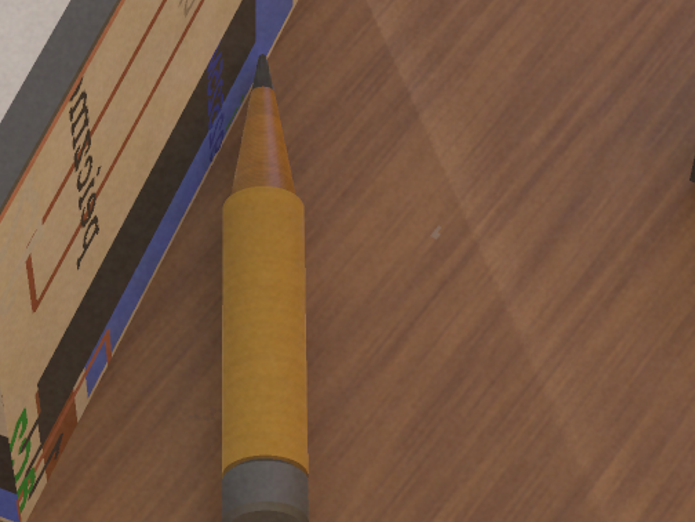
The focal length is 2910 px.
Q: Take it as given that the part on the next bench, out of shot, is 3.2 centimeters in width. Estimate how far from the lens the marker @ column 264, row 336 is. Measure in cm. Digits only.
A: 44.7
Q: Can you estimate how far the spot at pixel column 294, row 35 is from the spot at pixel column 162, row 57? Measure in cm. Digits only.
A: 6.9
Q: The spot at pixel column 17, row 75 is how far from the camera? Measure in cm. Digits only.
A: 39.4
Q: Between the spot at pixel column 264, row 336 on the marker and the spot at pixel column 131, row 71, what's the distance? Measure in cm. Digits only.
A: 5.3
